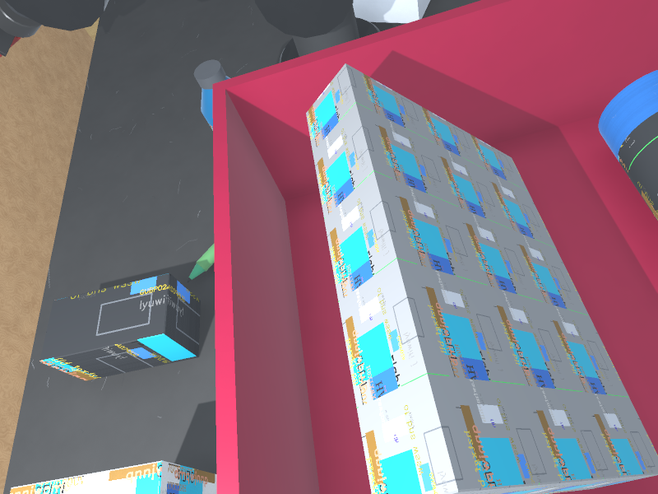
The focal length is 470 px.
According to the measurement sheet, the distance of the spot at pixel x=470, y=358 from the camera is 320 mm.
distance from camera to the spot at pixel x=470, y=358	320 mm
